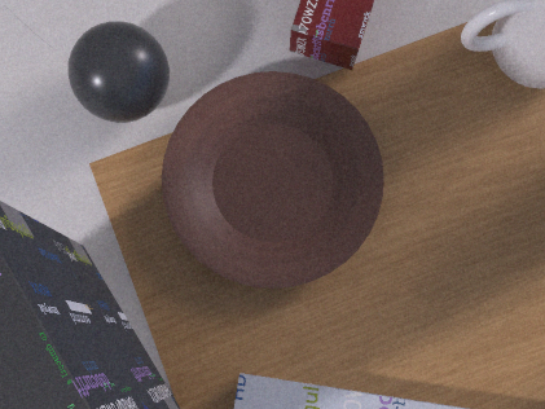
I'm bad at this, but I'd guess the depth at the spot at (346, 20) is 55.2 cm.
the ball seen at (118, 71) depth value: 45.1 cm
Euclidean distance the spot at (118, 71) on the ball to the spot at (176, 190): 8.7 cm
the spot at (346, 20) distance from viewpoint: 48.6 cm
